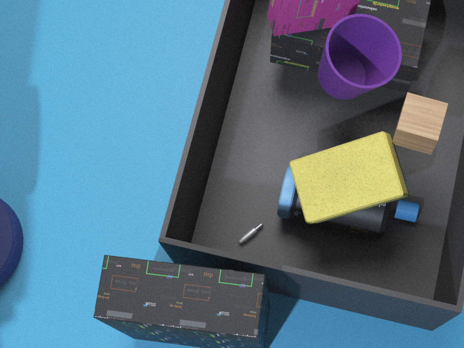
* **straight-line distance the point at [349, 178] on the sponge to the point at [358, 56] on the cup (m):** 0.143
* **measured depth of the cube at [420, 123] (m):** 0.858
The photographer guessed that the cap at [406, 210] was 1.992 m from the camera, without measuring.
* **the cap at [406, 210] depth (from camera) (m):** 0.973
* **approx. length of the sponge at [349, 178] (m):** 0.113
